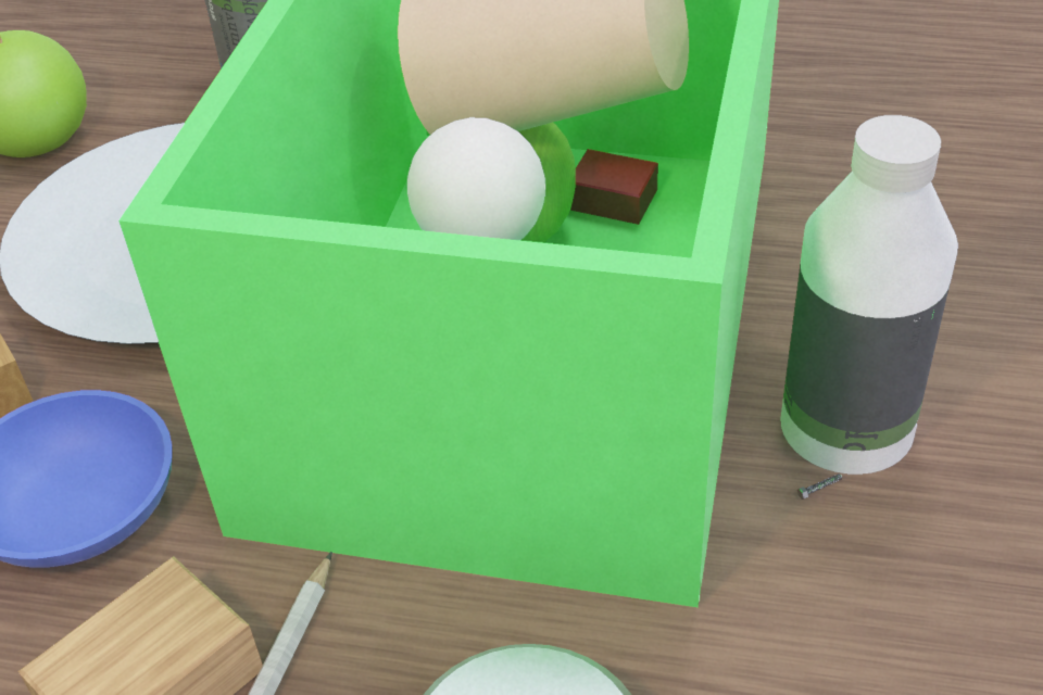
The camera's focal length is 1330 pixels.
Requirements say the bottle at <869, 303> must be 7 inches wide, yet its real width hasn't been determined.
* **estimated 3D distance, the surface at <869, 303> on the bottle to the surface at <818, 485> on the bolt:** 4 inches.
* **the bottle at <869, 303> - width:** 2 inches.
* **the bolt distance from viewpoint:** 22 inches.
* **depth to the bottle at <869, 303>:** 20 inches.
